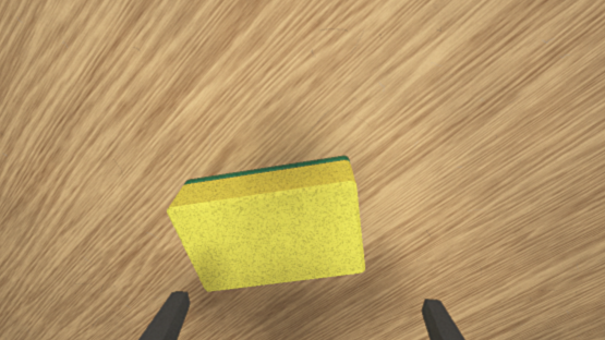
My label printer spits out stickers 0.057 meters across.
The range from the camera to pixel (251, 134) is 0.189 meters.
